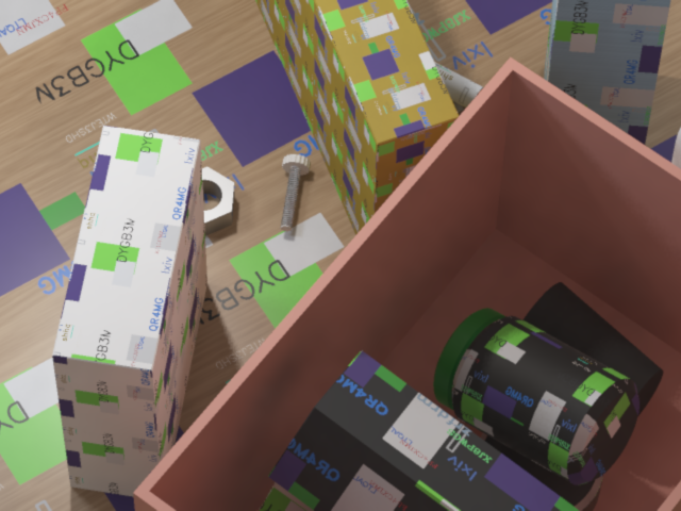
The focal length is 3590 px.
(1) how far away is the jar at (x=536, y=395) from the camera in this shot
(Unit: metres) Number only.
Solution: 2.28
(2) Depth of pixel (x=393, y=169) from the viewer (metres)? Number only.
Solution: 2.33
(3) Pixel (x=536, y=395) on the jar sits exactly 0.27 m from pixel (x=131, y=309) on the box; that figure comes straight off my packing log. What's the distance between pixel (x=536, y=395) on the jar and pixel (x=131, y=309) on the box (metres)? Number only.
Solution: 0.27
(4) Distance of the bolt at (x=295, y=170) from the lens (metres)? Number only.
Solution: 2.51
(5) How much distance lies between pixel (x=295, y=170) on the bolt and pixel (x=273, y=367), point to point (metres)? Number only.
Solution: 0.3
